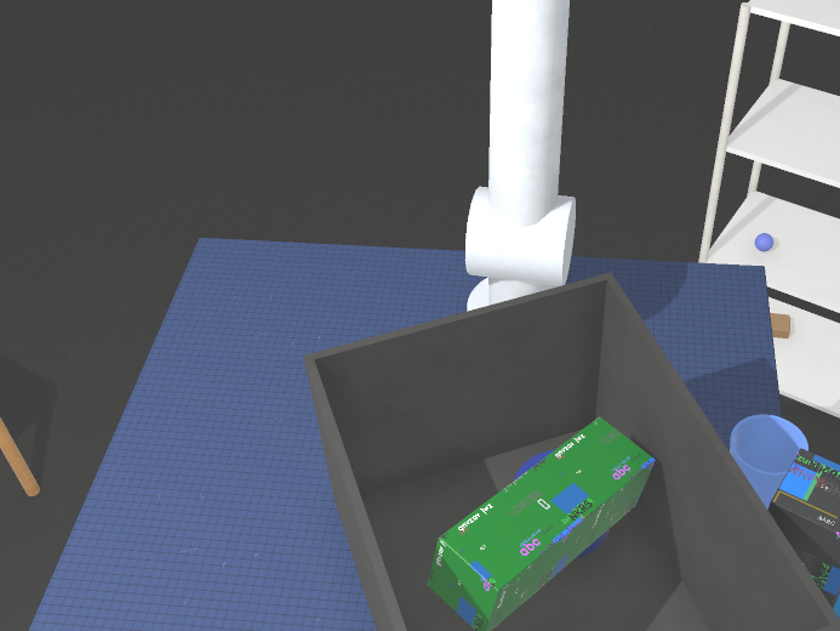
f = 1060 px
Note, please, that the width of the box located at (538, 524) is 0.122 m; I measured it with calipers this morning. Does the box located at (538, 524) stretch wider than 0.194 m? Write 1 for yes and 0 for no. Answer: 0
